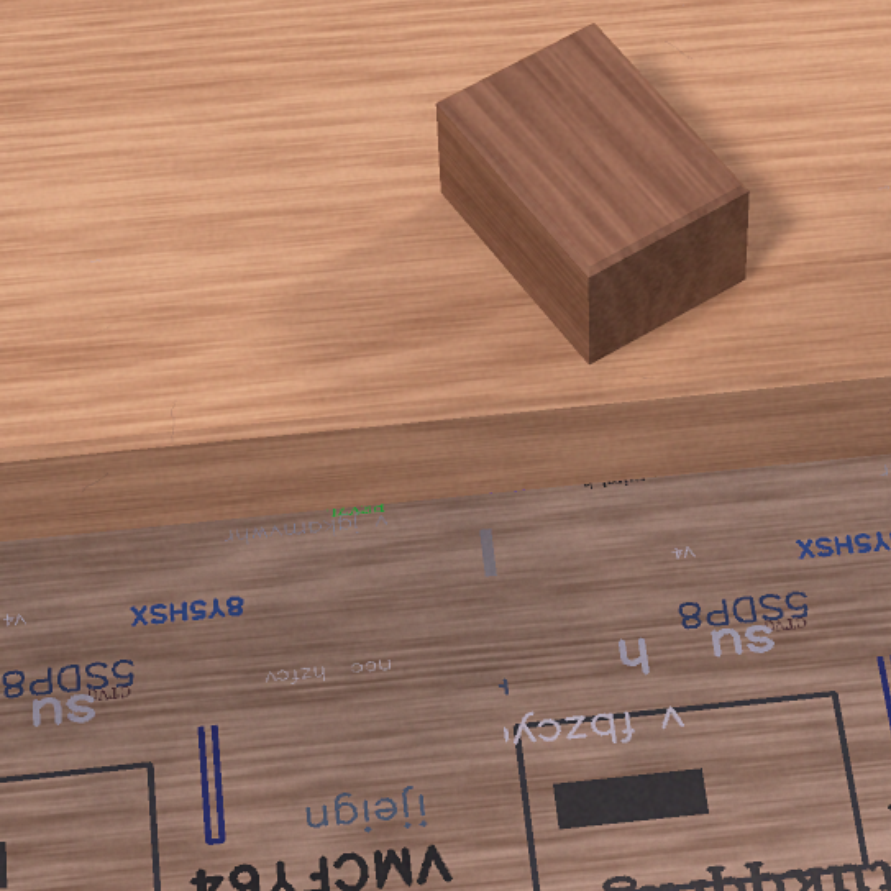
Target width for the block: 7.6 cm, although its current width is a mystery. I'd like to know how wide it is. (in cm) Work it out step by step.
Depth ≈ 74.5 cm
Opposite edges: (494, 74), (693, 306)
Size in the image = √((693 − 494)² + (306 − 74)²) = 306 px
Focal length ≈ 3830 px
Actual size = depth × size in the image ÷ focal length = 74.5 × 306 ÷ 3830 = 6.0 cm
